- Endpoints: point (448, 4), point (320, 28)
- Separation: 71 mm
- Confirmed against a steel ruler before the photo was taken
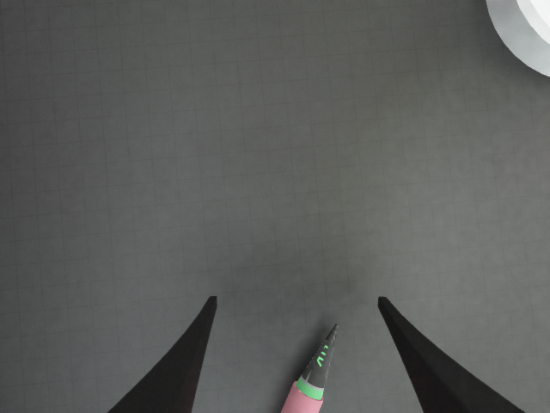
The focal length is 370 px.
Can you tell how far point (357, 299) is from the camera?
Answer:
194 mm
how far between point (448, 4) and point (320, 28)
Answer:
71 mm
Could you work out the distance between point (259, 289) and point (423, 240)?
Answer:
89 mm
